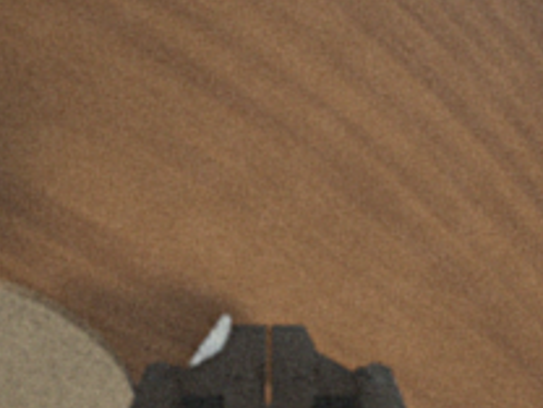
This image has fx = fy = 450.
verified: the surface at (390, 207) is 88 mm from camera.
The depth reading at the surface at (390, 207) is 88 mm.
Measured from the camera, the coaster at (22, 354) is 109 mm away.
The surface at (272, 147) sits 83 mm from the camera.
